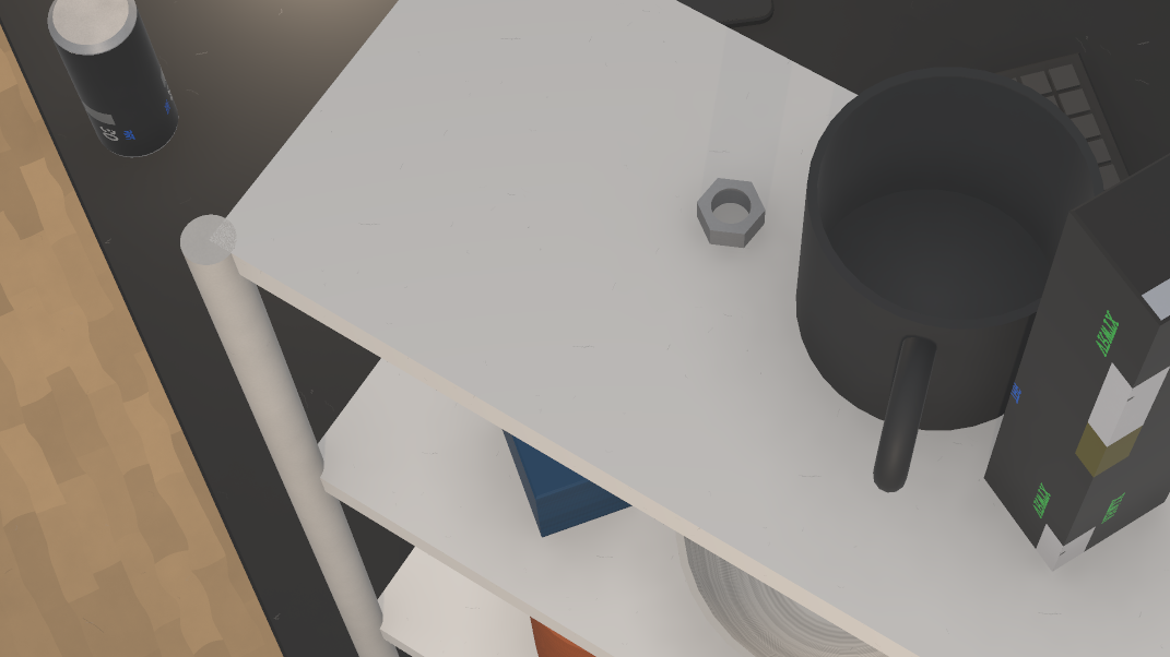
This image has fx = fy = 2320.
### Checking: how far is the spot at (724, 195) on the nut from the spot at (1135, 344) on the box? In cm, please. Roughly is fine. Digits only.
22

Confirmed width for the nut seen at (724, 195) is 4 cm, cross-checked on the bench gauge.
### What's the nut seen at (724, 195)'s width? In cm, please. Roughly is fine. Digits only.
4

